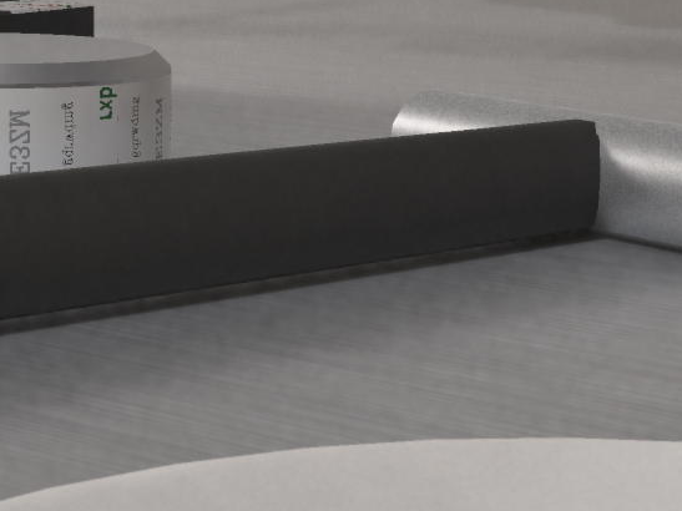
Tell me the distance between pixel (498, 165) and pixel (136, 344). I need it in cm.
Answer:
It comes to 10.7 centimeters.
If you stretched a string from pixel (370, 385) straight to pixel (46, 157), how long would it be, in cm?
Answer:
Looks like 15.3 centimeters.
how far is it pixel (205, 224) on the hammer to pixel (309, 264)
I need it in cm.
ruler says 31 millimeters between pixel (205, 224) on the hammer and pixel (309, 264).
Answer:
The answer is 3.1 centimeters.
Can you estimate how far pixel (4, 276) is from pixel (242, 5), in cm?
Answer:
Straight line: 79.6 centimeters.
